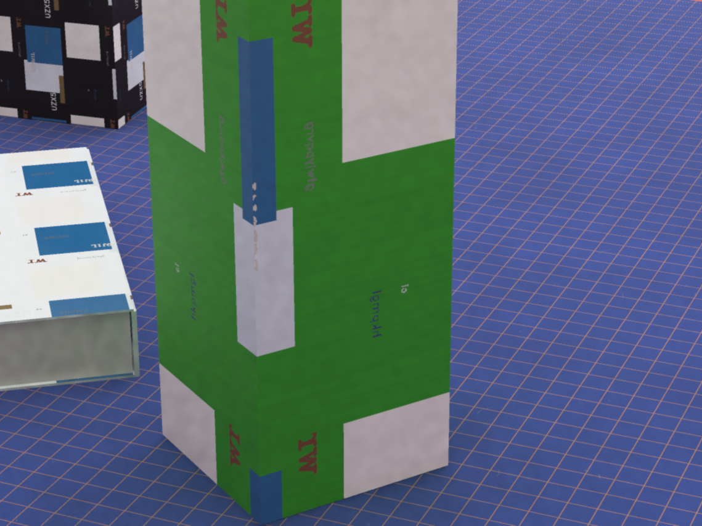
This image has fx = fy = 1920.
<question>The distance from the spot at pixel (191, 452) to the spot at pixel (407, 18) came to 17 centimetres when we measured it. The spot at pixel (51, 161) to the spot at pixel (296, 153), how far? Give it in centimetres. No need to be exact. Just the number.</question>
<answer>29</answer>
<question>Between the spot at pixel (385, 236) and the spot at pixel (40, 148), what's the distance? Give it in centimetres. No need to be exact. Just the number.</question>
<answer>37</answer>
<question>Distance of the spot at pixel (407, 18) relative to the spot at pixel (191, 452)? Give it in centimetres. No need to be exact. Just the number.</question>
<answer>17</answer>
